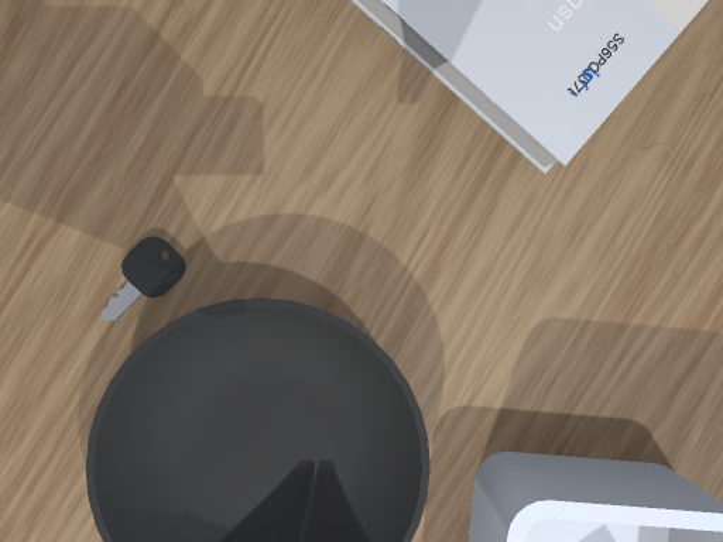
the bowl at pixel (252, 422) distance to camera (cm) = 21.7
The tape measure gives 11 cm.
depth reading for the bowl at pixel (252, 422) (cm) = 11
